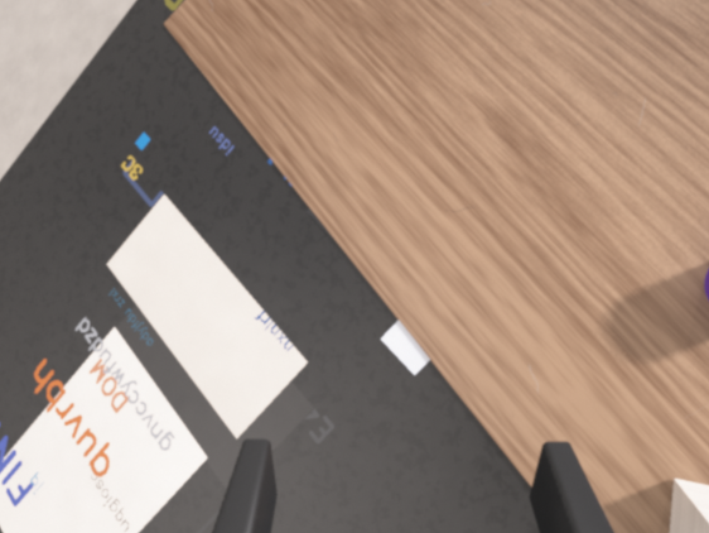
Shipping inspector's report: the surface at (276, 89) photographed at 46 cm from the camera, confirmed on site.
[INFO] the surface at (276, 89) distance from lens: 46 cm
